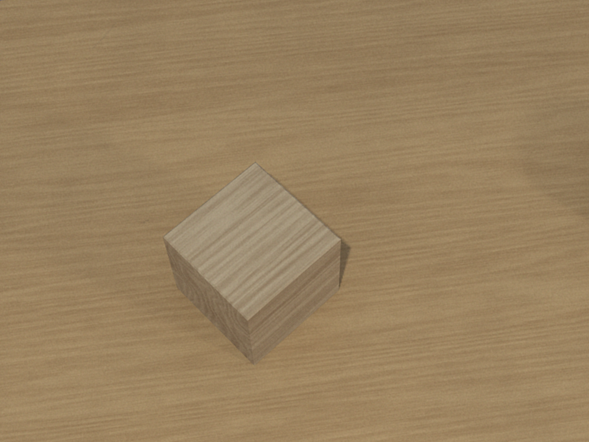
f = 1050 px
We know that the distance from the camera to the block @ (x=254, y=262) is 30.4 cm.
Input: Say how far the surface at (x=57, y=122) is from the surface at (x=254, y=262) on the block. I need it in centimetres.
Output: 11 centimetres
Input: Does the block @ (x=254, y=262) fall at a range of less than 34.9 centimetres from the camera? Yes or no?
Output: yes
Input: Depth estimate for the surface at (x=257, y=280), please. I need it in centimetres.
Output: 30.1 centimetres
